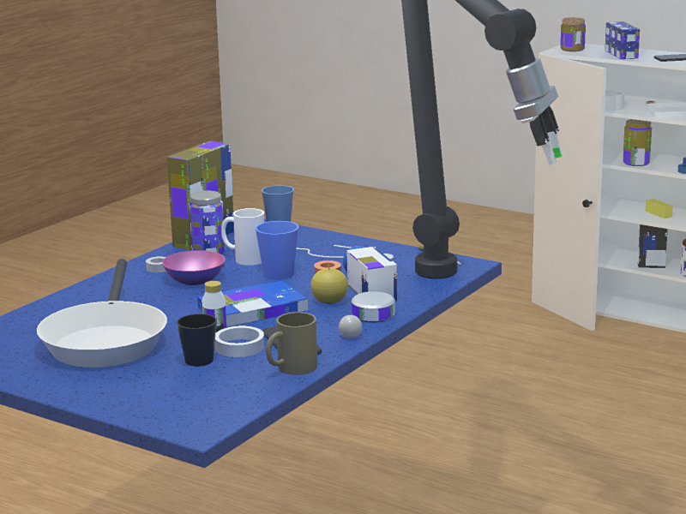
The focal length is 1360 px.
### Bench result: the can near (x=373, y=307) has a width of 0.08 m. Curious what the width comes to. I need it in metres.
0.08 m

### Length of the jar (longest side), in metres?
0.13 m

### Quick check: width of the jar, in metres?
0.07 m

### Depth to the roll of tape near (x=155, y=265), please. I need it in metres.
2.81 m

